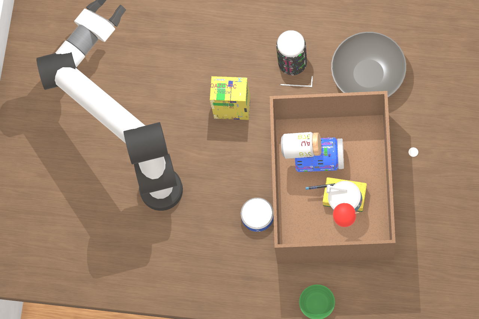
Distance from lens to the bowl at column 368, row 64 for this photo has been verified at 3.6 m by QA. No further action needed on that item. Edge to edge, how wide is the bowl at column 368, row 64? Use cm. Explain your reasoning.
Depth ≈ 360.0 cm (given)
Edge pixels: (332, 59), (406, 67)
Span in the image = √((406 - 332)² + (67 - 59)²) = 74 px
Focal length ≈ 1730 px
Physical span = depth · span in the image / focal length = 360.0 · 74 / 1730 = 15.4 cm
